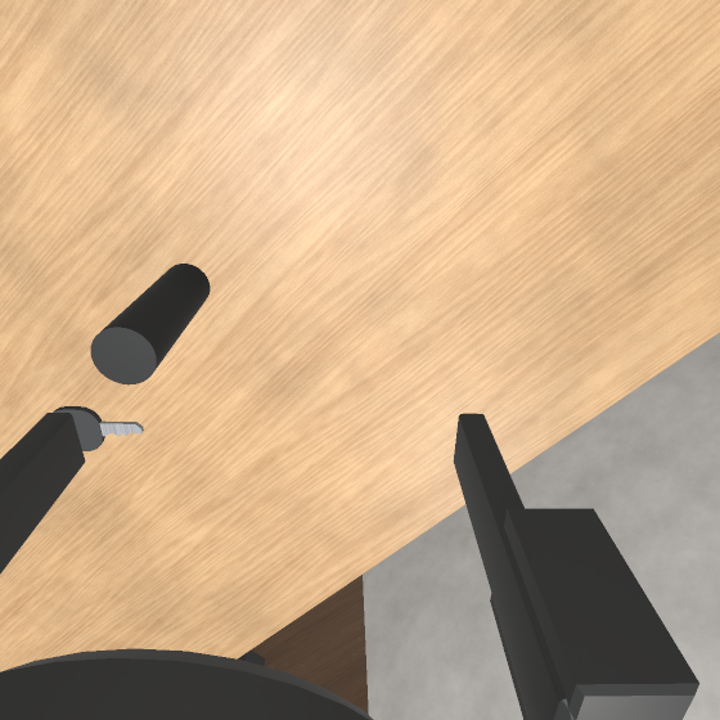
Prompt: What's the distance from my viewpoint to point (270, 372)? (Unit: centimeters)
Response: 25.7 centimetres

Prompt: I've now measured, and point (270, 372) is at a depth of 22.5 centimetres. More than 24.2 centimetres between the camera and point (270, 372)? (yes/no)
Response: No

